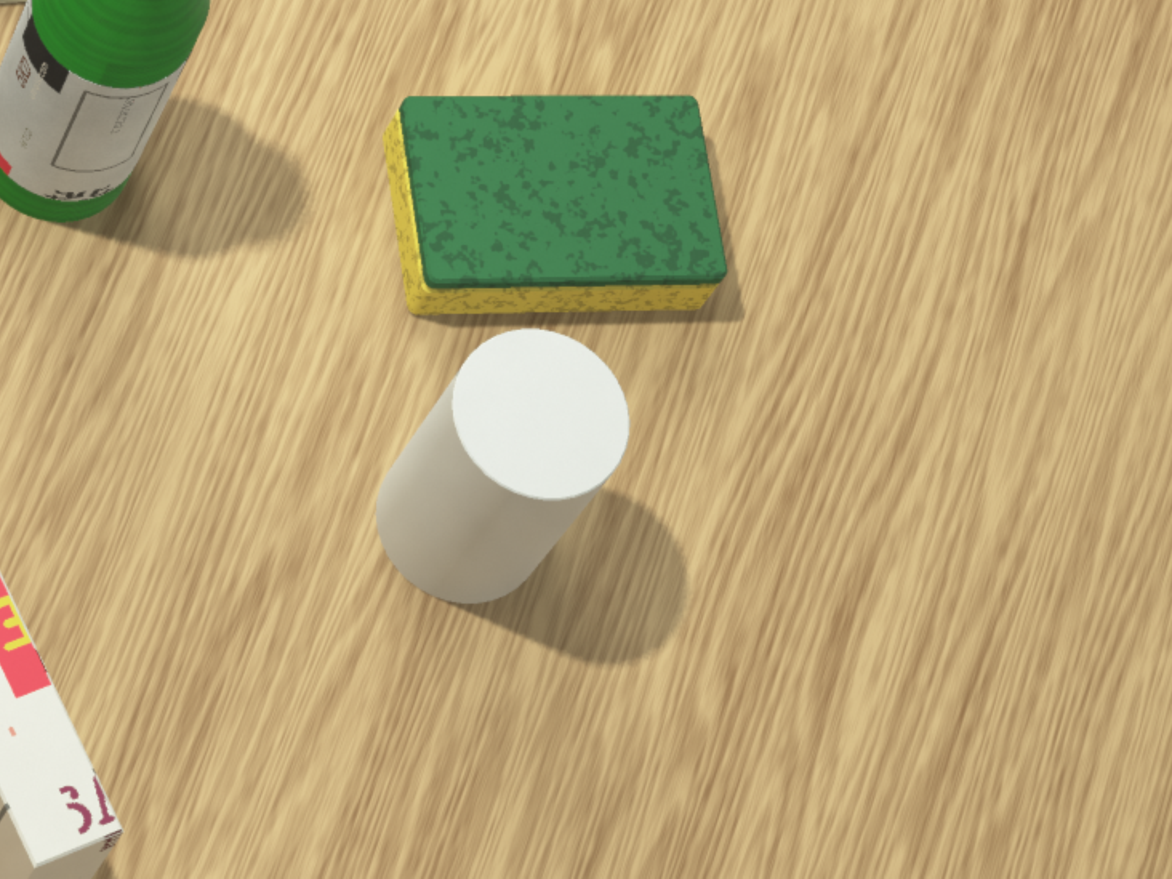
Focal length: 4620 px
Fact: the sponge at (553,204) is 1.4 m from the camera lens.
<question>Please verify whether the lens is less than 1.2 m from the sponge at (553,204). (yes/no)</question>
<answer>No</answer>
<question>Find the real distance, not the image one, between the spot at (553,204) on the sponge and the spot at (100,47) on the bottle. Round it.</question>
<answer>0.2 m</answer>
